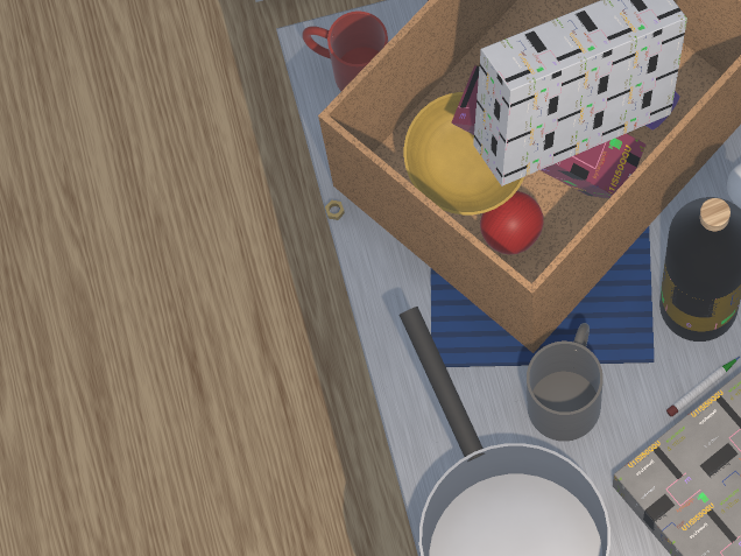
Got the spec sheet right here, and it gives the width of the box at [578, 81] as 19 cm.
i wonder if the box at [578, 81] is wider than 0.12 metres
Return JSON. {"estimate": true}
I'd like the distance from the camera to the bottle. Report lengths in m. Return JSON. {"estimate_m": 2.28}
